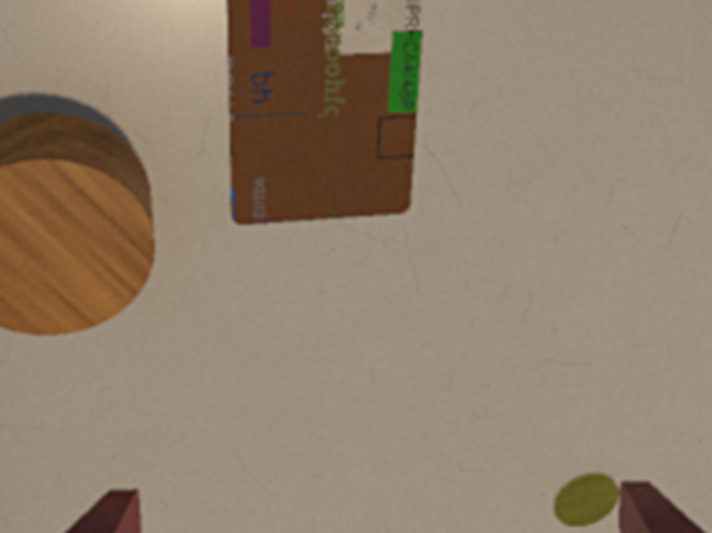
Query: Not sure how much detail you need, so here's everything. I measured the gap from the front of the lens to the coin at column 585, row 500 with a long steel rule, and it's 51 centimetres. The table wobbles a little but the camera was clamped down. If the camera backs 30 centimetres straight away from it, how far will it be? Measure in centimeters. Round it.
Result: 81 centimetres.
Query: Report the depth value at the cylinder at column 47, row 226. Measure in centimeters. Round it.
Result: ~35 centimetres.
